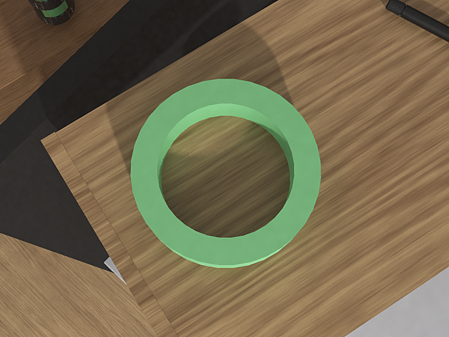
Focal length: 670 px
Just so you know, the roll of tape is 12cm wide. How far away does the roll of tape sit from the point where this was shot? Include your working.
Physical span ≈ 12.0 cm, as given
Edges: (154, 233), (297, 111)
Apparent span = √((297 - 154)² + (233 - 111)²) = 188 px
Distance = focal length × physical span / apparent span = 670 × 12.0 / 188 = 42.8 cm
